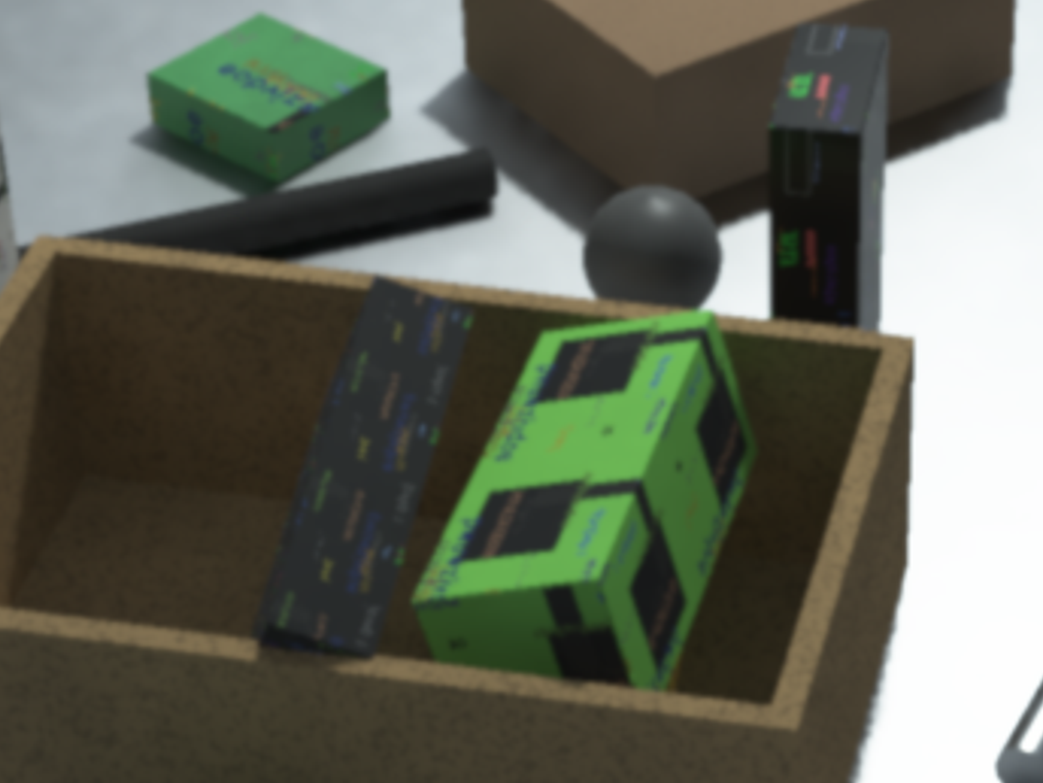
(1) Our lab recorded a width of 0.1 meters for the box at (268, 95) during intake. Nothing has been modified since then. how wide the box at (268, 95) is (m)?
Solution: 0.1 meters.
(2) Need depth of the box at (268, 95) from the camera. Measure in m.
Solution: 2 meters.
